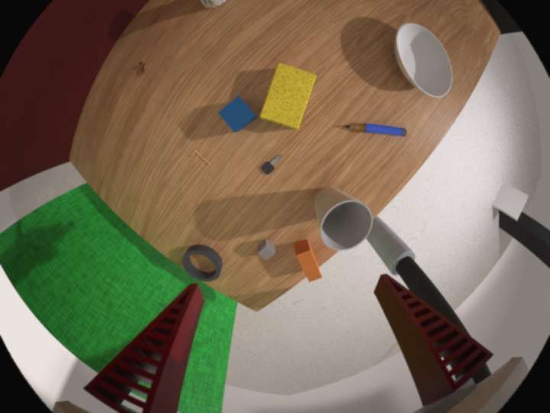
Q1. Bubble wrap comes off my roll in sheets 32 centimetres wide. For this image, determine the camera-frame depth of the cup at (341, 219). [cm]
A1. Approximately 35.3 centimetres.

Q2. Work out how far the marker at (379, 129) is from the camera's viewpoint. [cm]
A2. Maybe 29.8 centimetres.

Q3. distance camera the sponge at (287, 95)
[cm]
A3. The sponge at (287, 95) sits about 26.5 centimetres away.

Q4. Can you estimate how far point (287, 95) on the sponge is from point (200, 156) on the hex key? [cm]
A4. That's roughly 19.2 centimetres.

